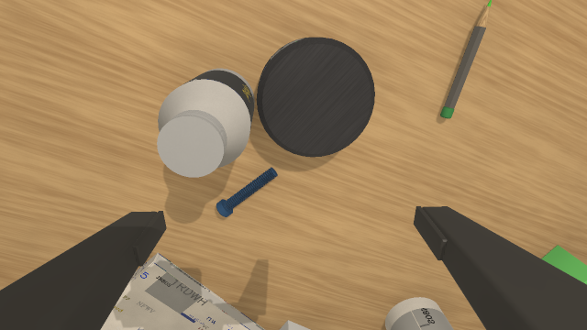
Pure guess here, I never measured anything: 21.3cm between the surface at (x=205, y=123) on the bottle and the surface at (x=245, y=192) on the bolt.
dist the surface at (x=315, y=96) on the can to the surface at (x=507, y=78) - 17.1cm
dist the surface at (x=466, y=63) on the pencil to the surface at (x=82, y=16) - 28.5cm
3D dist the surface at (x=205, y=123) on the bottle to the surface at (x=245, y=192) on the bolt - 13.2cm
